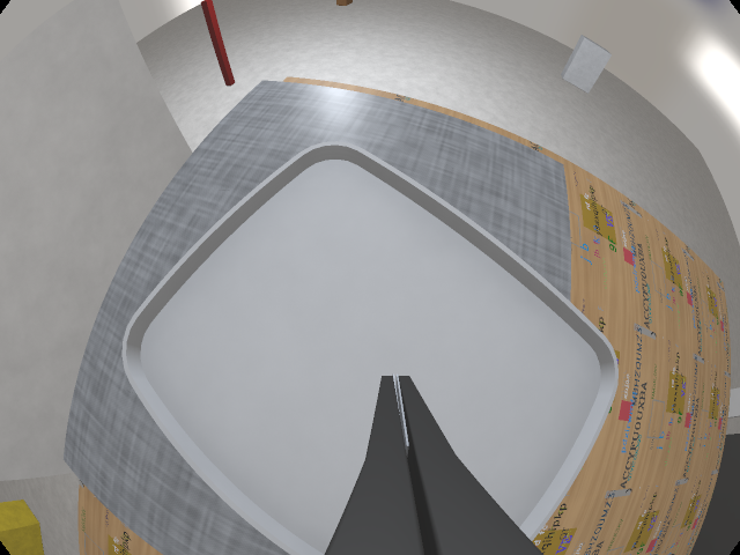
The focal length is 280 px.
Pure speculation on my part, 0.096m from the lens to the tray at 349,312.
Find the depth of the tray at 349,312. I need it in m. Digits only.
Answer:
0.171
